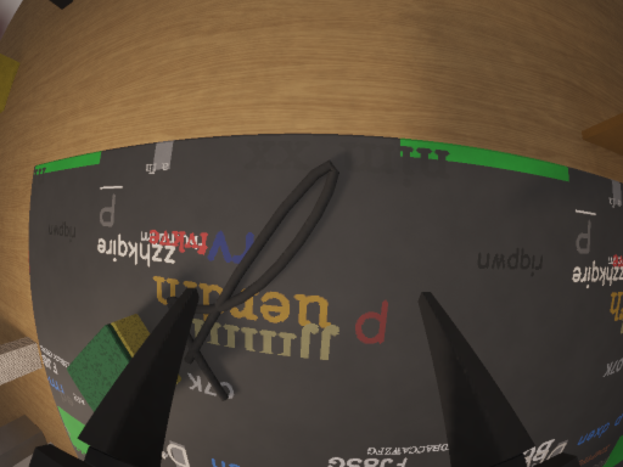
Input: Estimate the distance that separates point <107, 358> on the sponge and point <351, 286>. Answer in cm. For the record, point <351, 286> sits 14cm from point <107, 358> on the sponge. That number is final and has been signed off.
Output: I get 14 cm.
